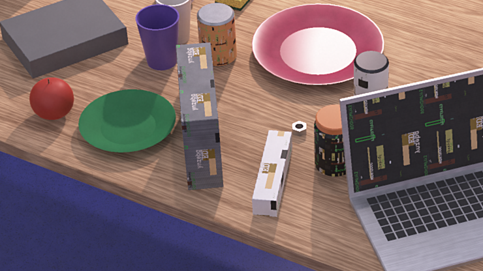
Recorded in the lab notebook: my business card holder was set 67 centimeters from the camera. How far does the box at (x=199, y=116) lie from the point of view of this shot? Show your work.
Physical span ≈ 27.1 cm
Endpoints: (192, 43), (206, 188)
Apparent span = √((206 - 192)² + (188 - 43)²) = 146 px
Focal length ≈ 1380 px
Depth = focal length · physical span / apparent span = 1380 · 27.1 / 146 = 256.2 cm
